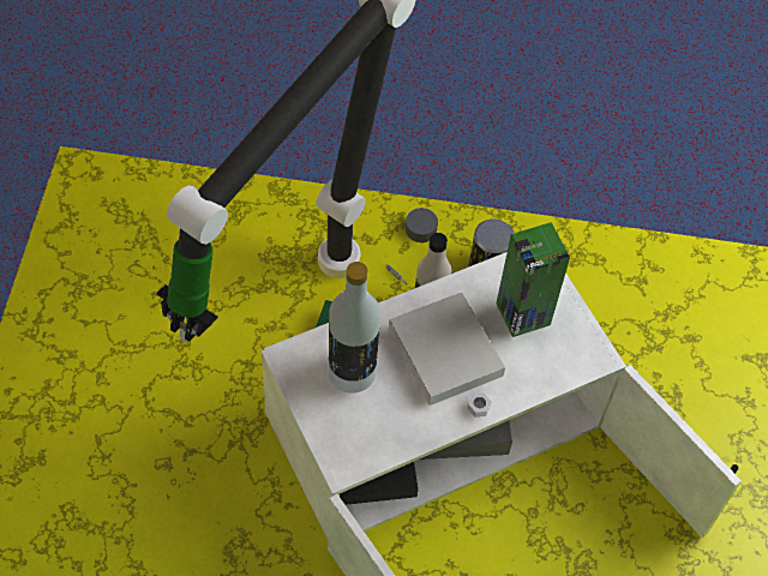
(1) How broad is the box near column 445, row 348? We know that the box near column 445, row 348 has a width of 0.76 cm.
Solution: Roughly 14 cm. The 0.76 cm figure must have the wrong number or unit.
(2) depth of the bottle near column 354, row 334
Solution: 202 cm
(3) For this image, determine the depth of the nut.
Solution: 218 cm
